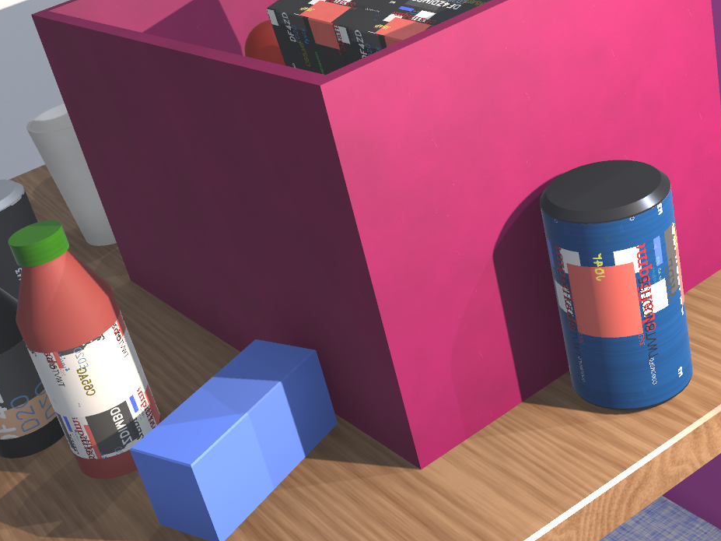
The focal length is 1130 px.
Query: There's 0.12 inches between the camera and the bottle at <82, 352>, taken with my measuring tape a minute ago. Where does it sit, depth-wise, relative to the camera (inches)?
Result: Roughly 25 inches. The 0.12 inches figure must have the wrong number or unit.
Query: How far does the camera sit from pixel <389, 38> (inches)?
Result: 25 inches
